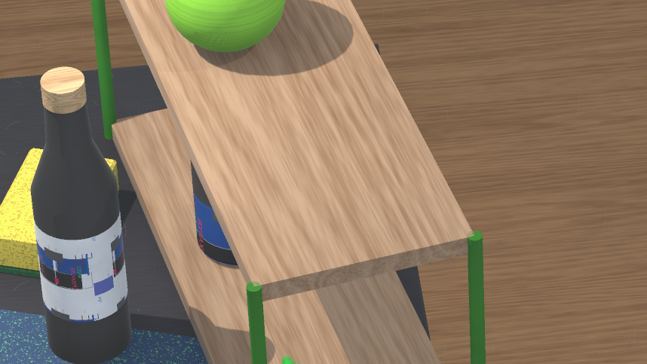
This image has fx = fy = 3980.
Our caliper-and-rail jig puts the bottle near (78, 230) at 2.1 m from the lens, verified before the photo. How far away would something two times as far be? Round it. 4.2 m
